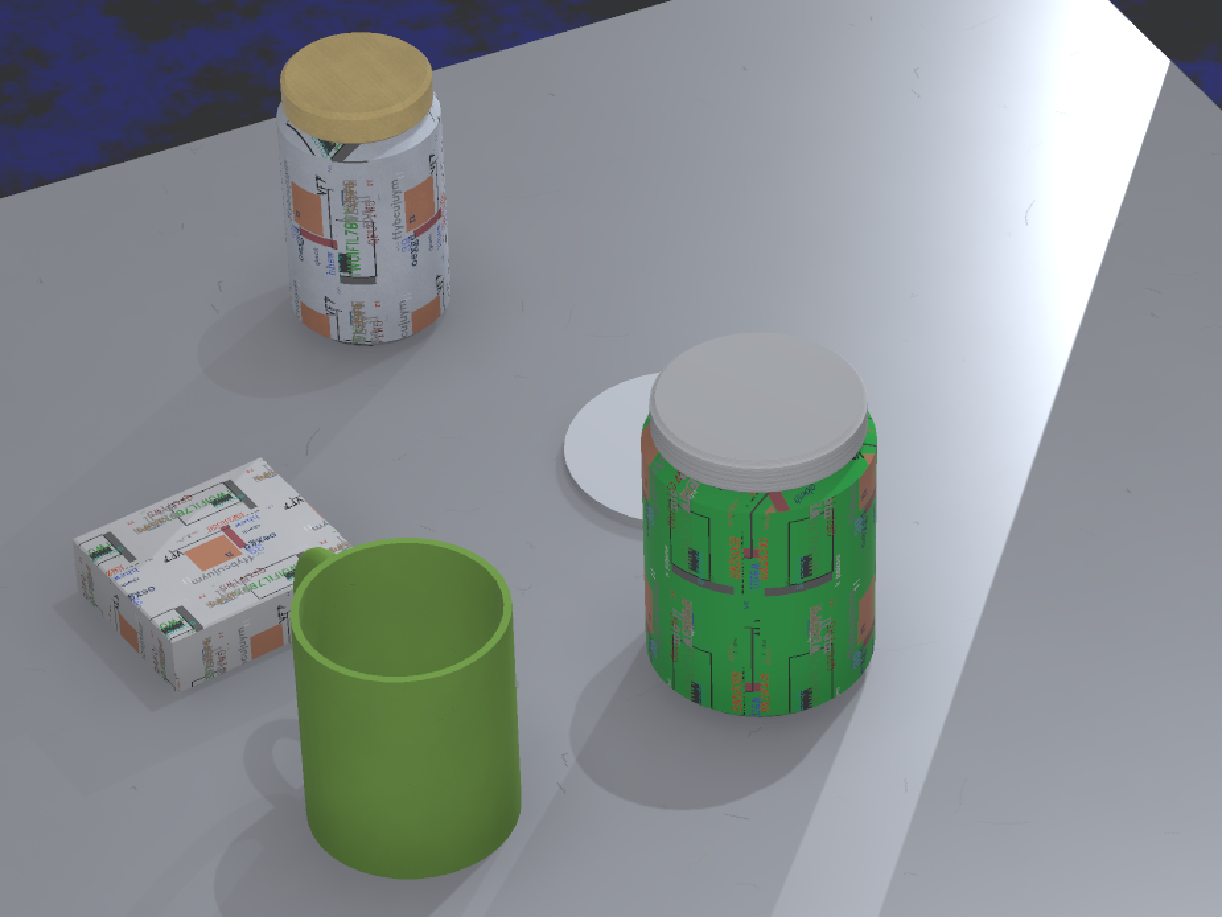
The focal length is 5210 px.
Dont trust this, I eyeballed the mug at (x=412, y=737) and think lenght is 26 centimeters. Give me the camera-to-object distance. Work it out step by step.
Actual size: about 12.4 cm
Opposite edges: (396, 538), (416, 878)
Size in the image = sqrt((416 - 396)^2 + (878 - 538)^2) = 341 px
Depth = focal length * actual size / size in the image = 5210 * 12.4 / 341 = 189.5 cm
